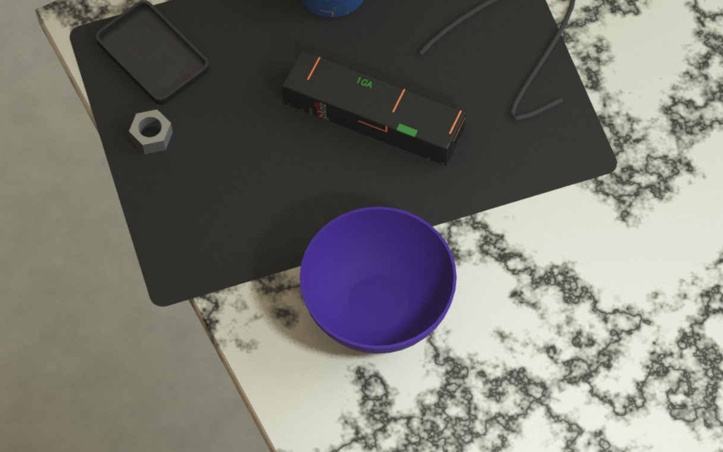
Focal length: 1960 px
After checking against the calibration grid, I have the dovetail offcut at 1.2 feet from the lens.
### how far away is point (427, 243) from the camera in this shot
It's 6.4 feet away.

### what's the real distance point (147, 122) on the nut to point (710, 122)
Approximately 1.9 feet.

